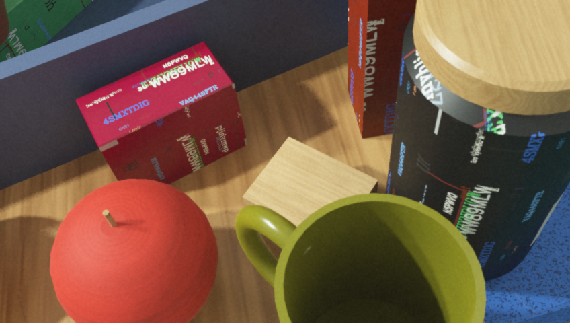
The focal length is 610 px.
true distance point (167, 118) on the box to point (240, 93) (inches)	3.2
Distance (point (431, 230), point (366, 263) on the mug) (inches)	2
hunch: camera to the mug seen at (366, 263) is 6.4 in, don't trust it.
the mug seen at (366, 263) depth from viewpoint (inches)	10.1
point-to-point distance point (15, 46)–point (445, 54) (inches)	11.7
